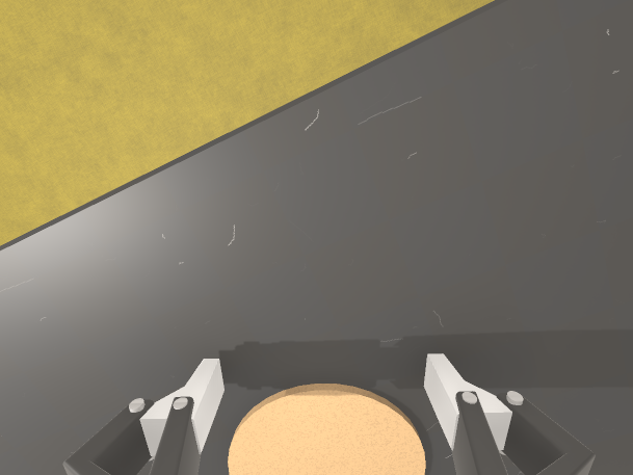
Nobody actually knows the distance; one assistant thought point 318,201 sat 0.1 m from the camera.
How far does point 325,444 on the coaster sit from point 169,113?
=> 0.827 m.
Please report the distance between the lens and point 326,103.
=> 0.103 m.
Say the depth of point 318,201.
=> 0.113 m.
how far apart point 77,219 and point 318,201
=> 0.092 m.
